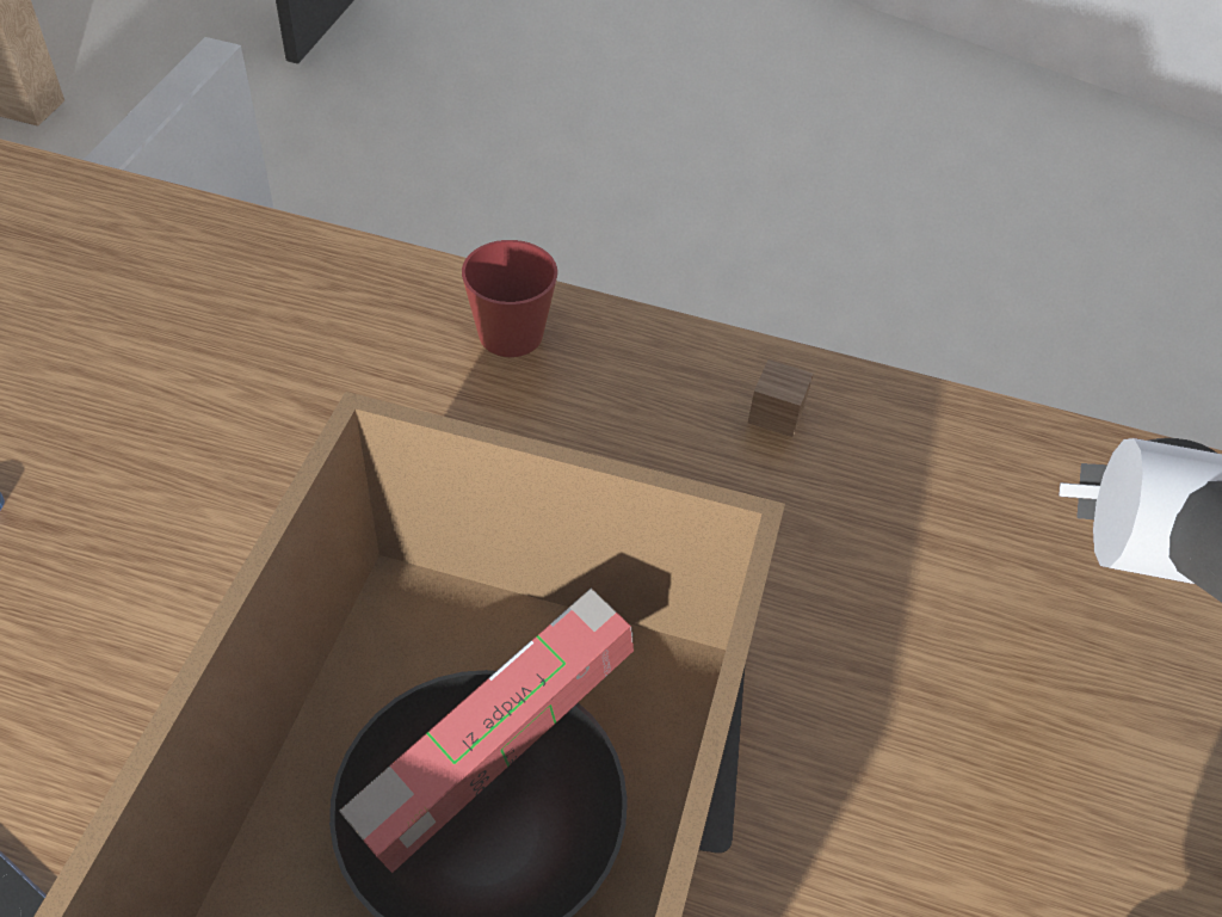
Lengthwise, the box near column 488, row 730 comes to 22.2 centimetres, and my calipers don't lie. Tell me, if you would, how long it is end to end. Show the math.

Actual span = 22.2 cm (from the question)
No estimate is needed, so the answer is 22.2 cm.
